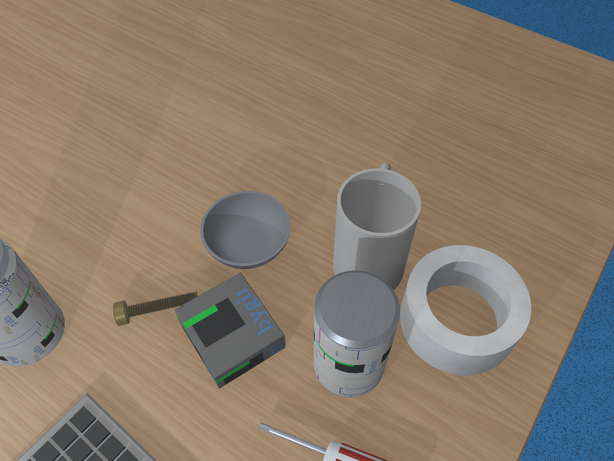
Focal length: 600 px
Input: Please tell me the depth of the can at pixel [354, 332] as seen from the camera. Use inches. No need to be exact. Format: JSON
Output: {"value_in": 17}
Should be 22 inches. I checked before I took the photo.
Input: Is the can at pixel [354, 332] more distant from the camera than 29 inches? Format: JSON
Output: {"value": false}
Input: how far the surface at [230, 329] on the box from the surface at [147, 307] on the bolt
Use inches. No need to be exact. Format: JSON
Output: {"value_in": 4}
